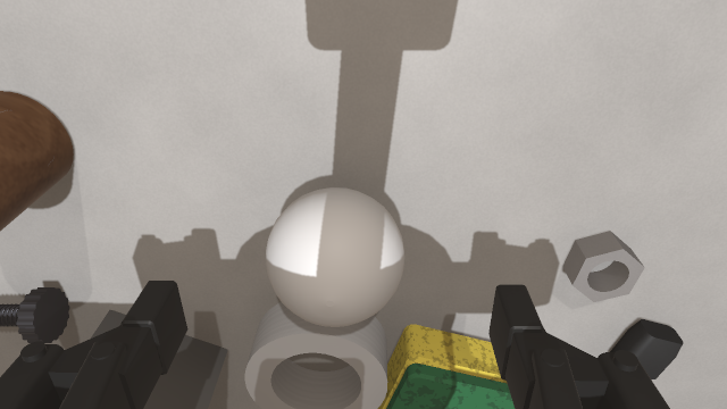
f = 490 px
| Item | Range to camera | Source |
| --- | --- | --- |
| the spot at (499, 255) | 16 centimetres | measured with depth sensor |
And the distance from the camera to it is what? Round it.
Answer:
16 centimetres.
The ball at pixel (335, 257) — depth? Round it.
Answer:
~12 centimetres.
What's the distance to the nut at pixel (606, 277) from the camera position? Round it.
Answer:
~16 centimetres.
